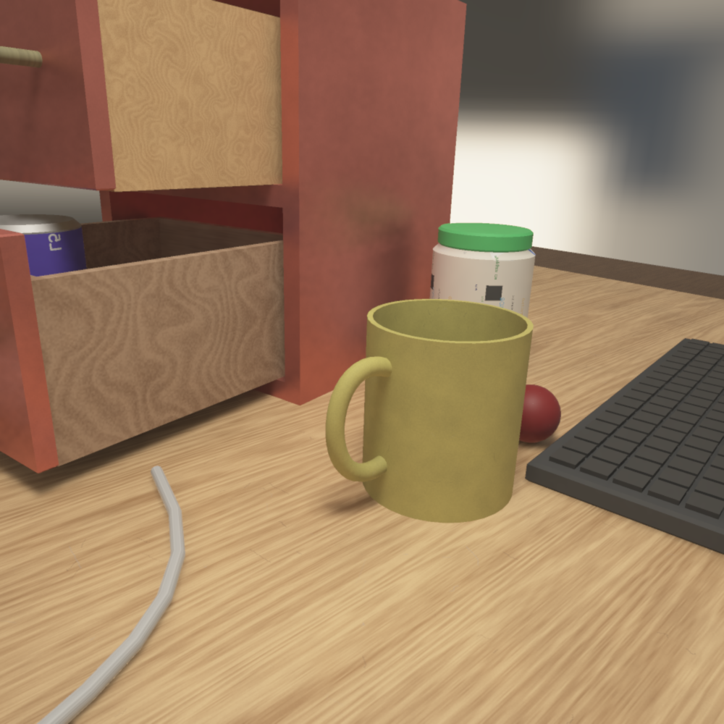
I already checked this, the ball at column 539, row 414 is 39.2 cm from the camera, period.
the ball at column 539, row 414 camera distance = 39.2 cm
